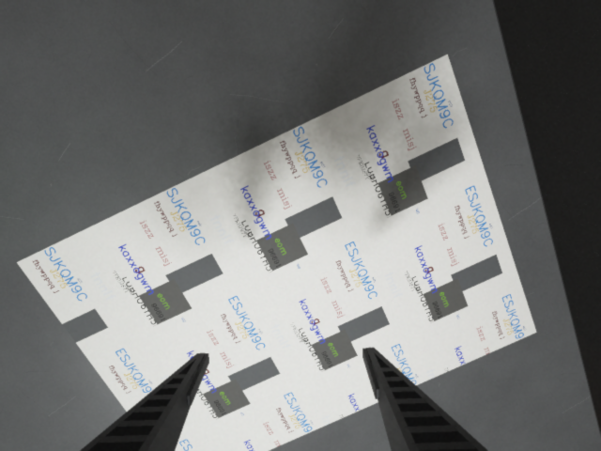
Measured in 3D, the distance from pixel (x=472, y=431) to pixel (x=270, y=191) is 252 mm.
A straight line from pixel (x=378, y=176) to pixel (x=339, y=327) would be 110 mm long.
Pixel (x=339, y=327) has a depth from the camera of 265 mm.
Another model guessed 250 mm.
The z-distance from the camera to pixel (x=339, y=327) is 265 mm.
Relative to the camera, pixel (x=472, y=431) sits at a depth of 298 mm.
